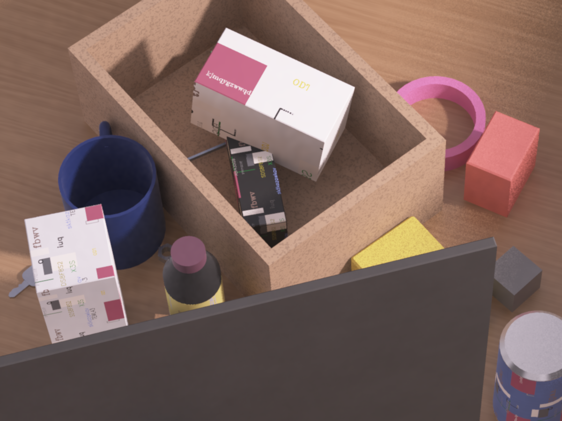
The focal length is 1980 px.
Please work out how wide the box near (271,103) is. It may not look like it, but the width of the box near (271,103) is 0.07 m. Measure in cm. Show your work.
Physical size = 7.0 cm (from the question)
No estimate is needed, so the answer is 7.0 cm.
